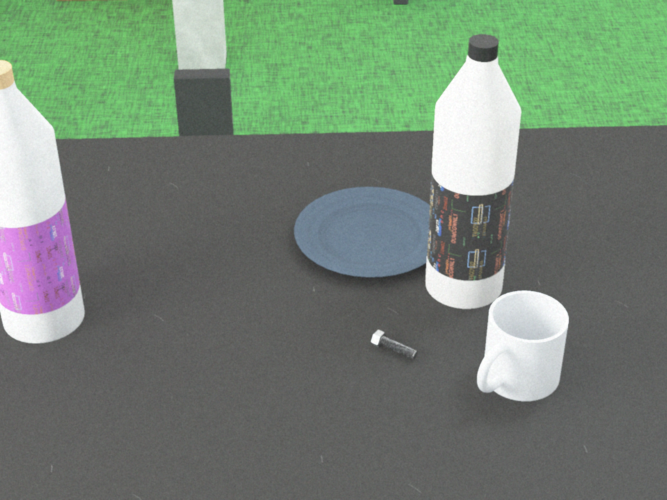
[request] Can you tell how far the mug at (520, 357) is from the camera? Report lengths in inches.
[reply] 47.1
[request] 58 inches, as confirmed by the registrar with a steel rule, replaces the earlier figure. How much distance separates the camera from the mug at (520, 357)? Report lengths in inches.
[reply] 58
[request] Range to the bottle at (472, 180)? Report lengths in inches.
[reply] 60.2
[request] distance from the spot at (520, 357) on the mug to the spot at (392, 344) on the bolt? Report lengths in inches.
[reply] 7.3
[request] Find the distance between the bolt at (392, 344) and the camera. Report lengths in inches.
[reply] 62.2
